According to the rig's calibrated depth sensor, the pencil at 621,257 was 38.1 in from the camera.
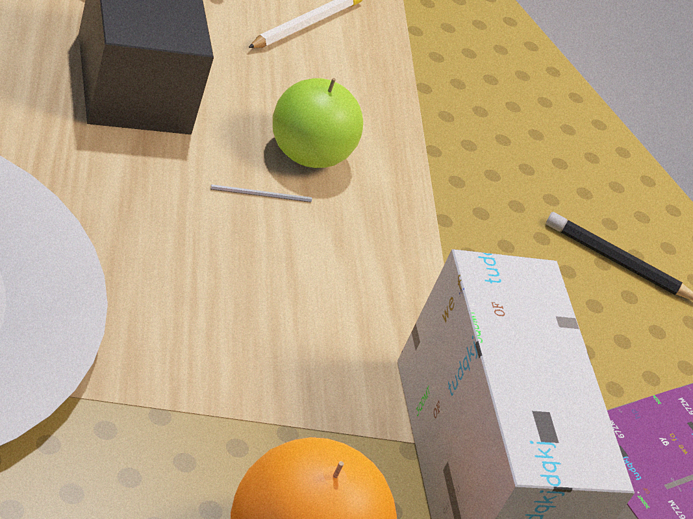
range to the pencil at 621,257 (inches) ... 38.1
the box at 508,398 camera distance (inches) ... 28.1
